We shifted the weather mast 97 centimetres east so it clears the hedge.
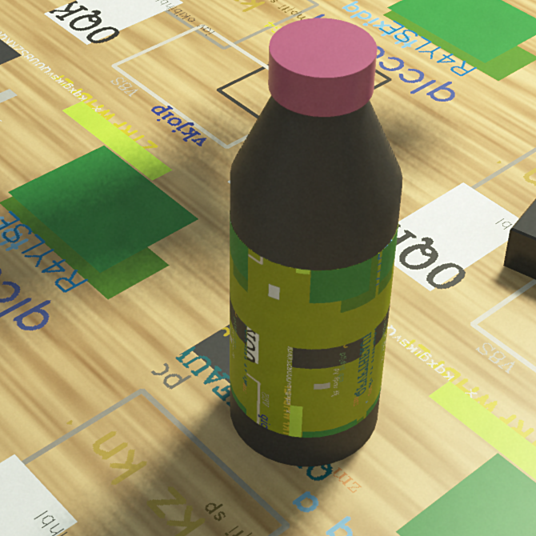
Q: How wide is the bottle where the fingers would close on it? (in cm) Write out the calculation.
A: Distance from the camera: about 40.5 cm
Edge pixels: (230, 242), (396, 242)
Size in the image = 396 - 230 = 166 px
Focal length: about 1340 px
Physical size = distance from the camera * size in the image / focal length = 40.5 * 166 / 1340 = 5.0 cm
